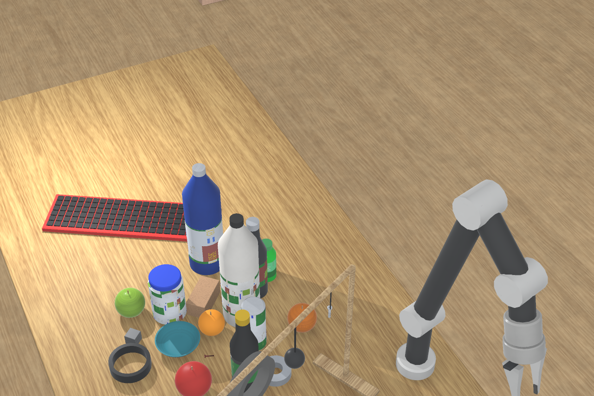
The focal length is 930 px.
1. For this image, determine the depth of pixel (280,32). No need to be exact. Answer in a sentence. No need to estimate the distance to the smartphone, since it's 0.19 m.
It's about 4.5 m away.
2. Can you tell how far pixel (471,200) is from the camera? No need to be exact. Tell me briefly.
Looks like 1.6 m.
